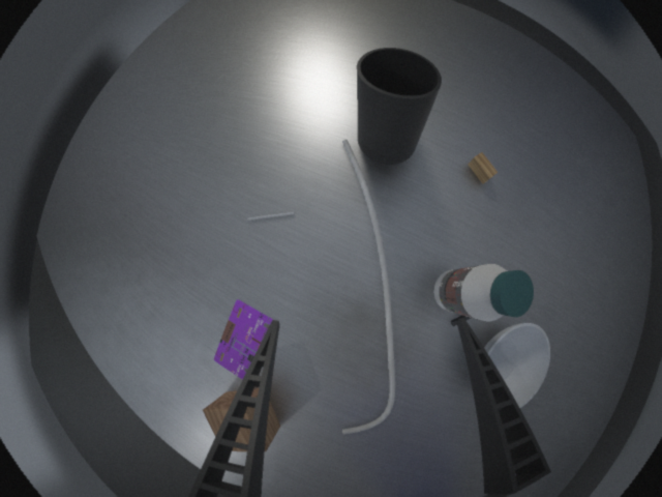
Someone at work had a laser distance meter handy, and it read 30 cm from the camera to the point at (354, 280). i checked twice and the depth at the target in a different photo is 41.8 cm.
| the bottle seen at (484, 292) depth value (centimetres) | 17.1 |
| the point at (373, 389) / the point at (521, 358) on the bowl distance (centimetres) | 23.1 |
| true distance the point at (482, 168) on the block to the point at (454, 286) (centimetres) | 18.8 |
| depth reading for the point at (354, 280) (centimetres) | 30 |
